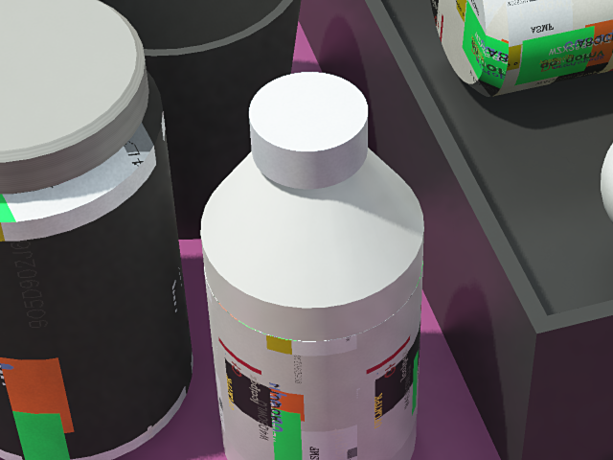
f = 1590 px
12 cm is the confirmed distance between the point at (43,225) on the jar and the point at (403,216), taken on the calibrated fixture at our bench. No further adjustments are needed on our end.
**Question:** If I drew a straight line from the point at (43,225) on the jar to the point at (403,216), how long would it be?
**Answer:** 12 cm

